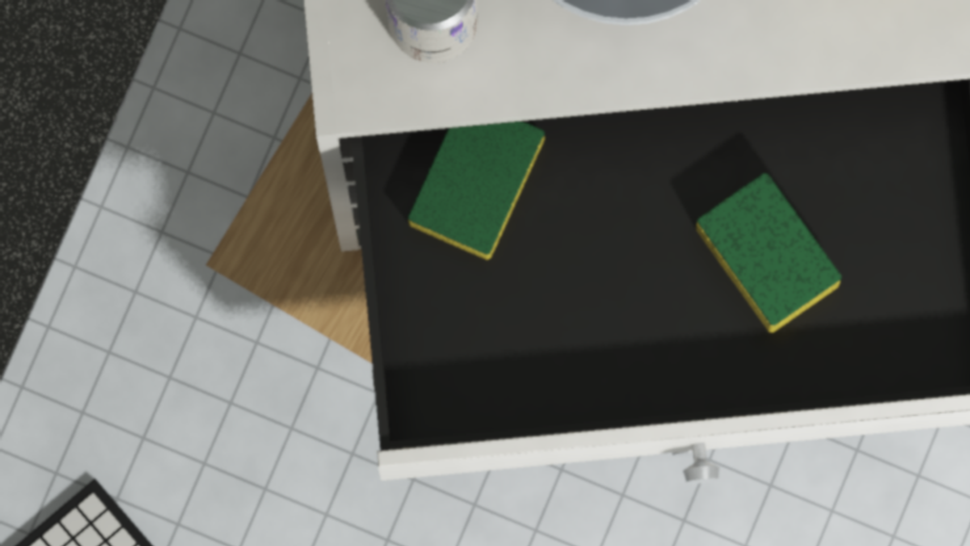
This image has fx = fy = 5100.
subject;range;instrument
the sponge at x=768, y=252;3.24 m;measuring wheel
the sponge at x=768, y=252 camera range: 3.24 m
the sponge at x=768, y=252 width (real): 0.06 m
